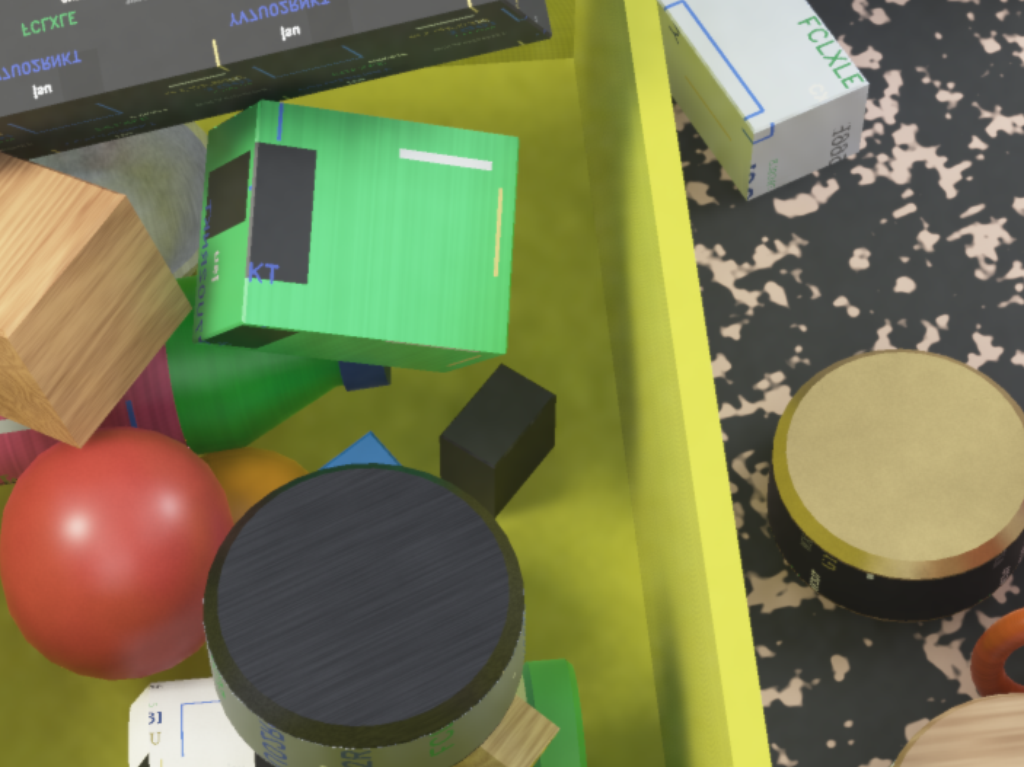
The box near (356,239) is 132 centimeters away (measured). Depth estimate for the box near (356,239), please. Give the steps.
Depth ≈ 132.0 cm (from the question)
There's nothing to calculate: the depth is 132.0 cm.
